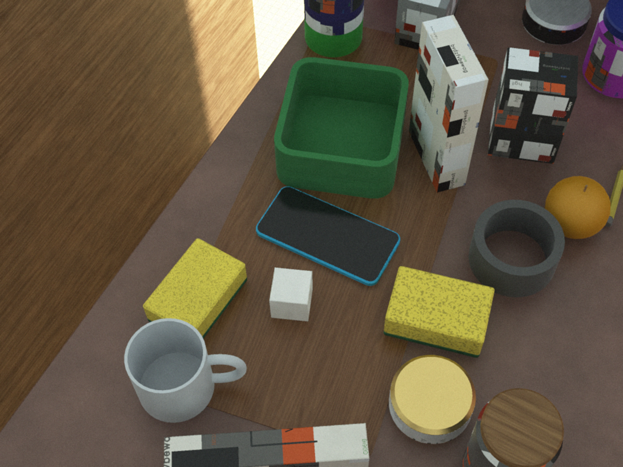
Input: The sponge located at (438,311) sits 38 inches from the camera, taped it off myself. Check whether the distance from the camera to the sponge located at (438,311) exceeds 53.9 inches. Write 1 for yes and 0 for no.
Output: 0
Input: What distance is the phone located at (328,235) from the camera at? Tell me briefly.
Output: Depth: 41.4 inches.
